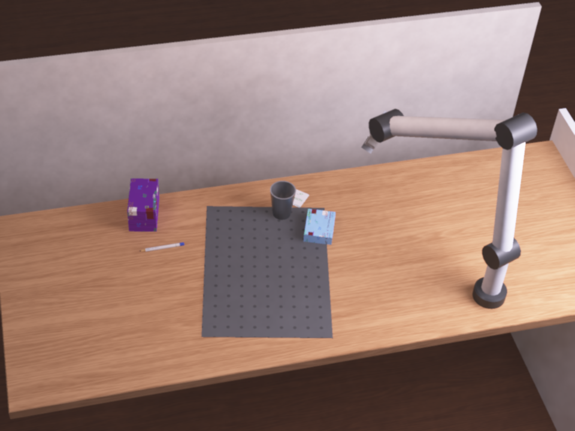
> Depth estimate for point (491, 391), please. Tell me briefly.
The camera is 3.33 m from point (491, 391).
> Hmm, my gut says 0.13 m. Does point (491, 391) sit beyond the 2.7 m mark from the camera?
yes
